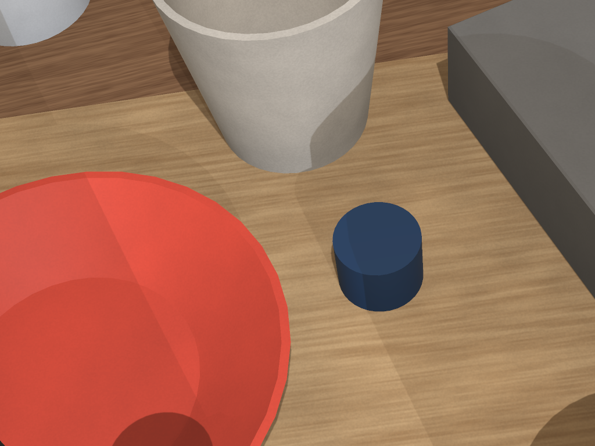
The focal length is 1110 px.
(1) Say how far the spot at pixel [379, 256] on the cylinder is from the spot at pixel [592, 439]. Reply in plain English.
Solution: They're about 90 millimetres apart.
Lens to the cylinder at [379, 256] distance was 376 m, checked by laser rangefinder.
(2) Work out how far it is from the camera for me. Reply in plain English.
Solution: About 376 millimetres, going by the photo. Is 376 m a typo?
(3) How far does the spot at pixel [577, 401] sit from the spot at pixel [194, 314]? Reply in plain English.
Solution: ~133 millimetres
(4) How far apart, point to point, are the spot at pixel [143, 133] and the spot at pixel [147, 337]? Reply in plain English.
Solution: Around 98 millimetres, point to point.
